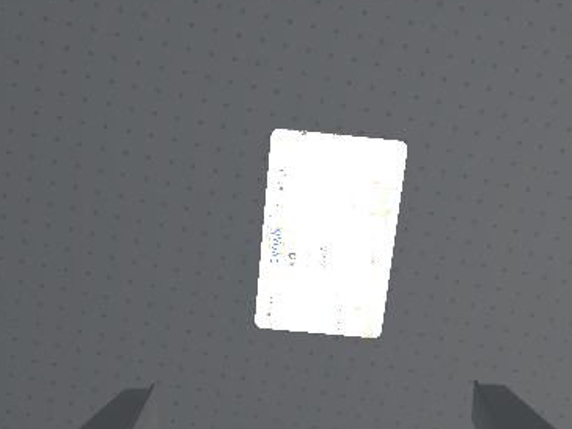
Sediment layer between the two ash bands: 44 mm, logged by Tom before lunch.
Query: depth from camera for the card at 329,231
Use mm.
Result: roughly 193 mm
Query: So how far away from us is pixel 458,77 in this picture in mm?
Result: roughly 171 mm
